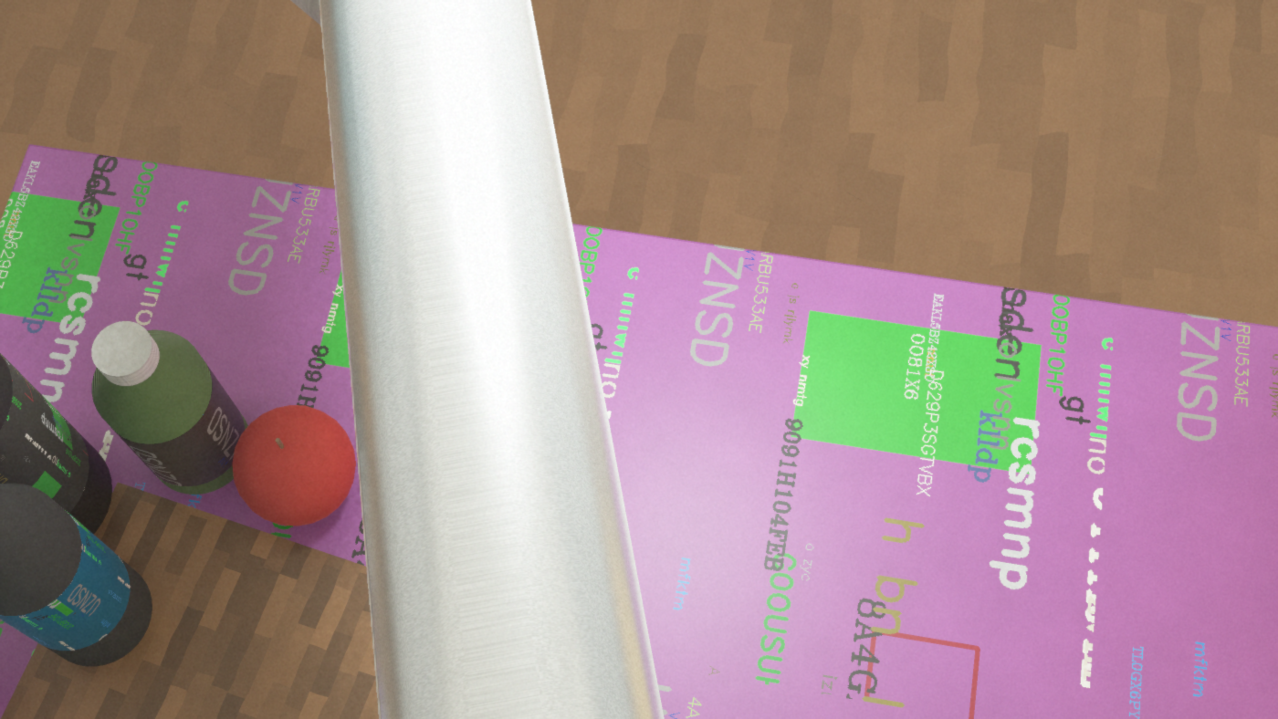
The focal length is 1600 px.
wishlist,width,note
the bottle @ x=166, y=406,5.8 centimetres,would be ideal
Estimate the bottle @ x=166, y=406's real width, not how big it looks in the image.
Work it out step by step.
Depth: about 83.3 cm
Endpoints: (126, 442), (208, 367)
Apparent span = sqrt((208 - 126)^2 + (442 - 367)^2) = 111 px
Real span = depth * apparent span / focal length = 83.3 * 111 / 1600 = 5.8 cm
